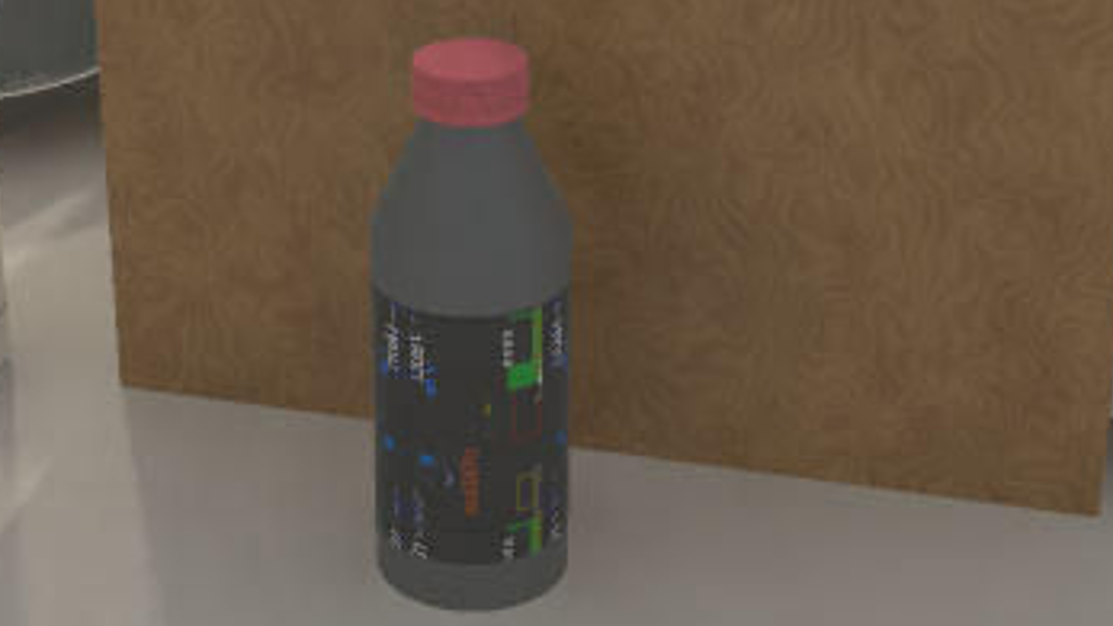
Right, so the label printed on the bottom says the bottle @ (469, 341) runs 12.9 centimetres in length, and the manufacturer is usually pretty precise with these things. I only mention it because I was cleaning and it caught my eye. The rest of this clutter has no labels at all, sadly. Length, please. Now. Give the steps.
Physical size ≈ 12.9 cm (your figure)
No estimate is needed, so the answer is 12.9 cm.
